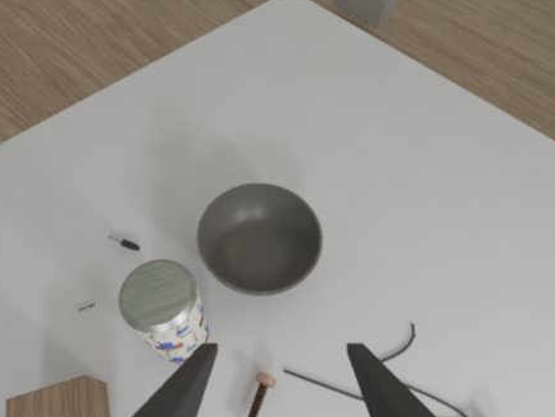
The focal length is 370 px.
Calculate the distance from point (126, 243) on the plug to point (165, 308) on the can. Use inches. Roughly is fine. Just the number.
7
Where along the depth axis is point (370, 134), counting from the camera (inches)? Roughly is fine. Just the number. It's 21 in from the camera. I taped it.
21
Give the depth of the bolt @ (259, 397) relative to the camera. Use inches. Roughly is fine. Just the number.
13
